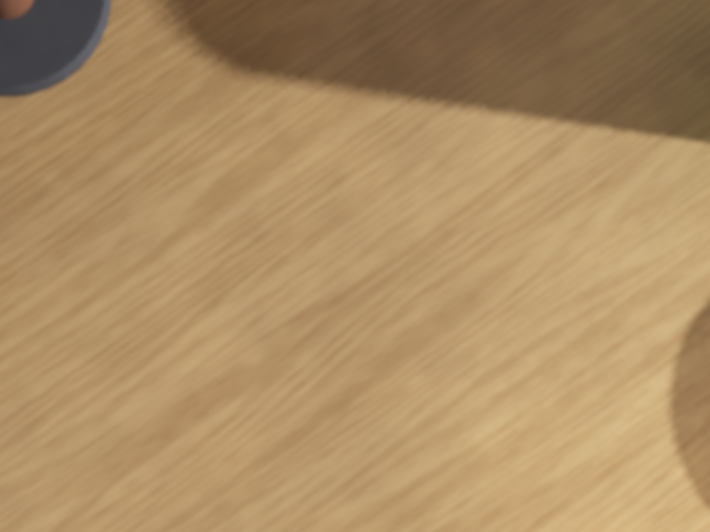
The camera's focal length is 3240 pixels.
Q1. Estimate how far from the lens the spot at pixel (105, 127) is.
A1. 108.9 cm

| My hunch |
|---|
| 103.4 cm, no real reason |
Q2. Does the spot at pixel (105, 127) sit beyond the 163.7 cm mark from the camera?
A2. no

